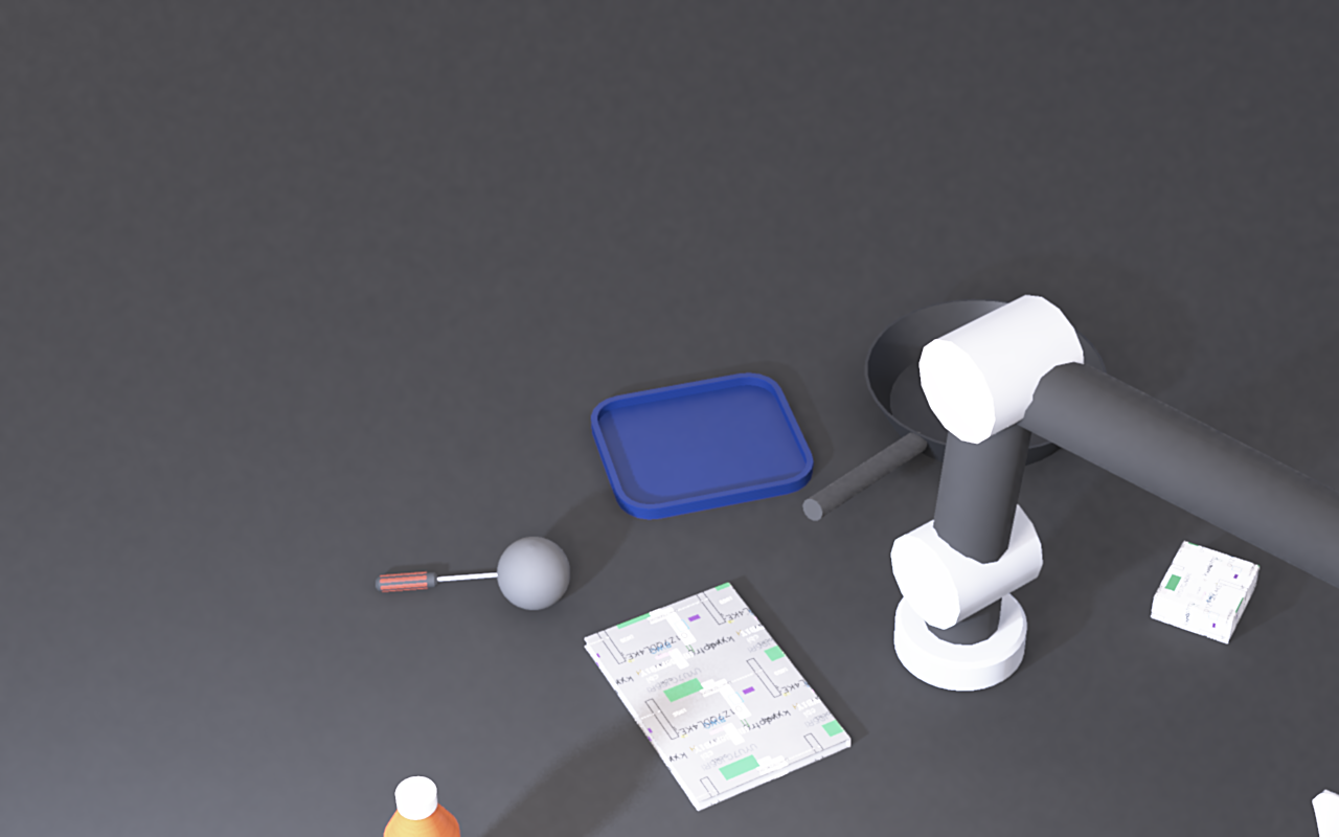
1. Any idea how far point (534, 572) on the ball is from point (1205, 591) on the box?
0.6 metres.
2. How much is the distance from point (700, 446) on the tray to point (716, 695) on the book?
0.34 metres.
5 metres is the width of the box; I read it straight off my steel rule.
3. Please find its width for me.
That 5 metres doesn't fit this picture. I'd estimate 0.07 metres.
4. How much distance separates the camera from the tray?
2.25 metres.
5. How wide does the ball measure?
0.07 metres.
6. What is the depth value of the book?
1.99 metres.
